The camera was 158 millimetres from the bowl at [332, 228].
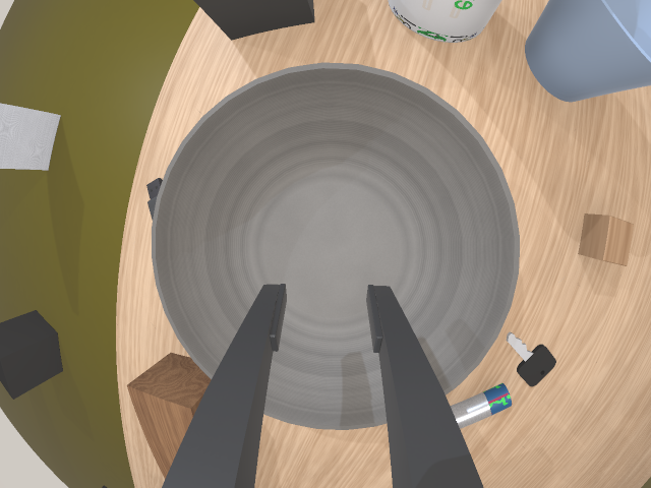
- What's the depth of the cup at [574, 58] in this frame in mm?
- The cup at [574, 58] sits 86 millimetres from the camera.
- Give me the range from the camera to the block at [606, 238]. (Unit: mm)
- The block at [606, 238] sits 112 millimetres from the camera.
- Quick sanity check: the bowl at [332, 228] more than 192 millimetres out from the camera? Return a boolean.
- false
